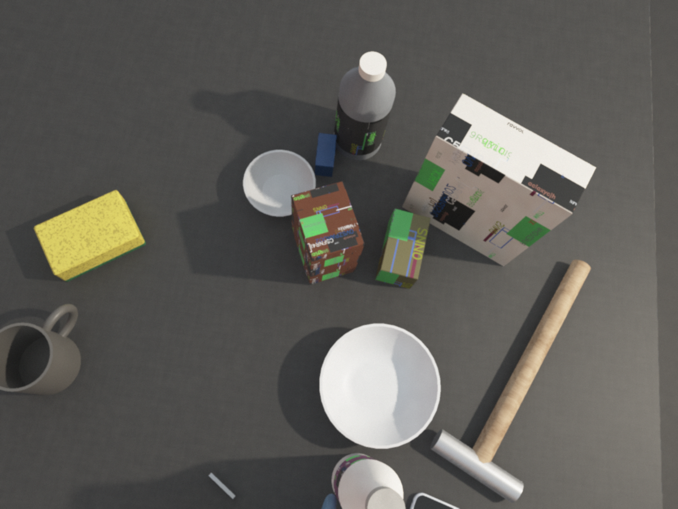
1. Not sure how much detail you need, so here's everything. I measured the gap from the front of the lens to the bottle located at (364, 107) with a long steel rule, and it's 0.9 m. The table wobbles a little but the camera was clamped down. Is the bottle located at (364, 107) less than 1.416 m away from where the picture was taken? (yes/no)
Yes
